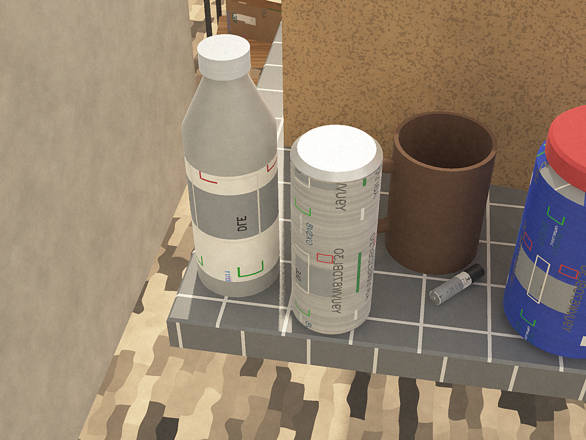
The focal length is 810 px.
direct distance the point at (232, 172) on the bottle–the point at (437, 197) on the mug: 137mm
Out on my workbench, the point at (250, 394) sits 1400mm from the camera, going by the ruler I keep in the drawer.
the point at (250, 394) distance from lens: 1400mm
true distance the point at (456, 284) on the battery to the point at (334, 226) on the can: 131mm
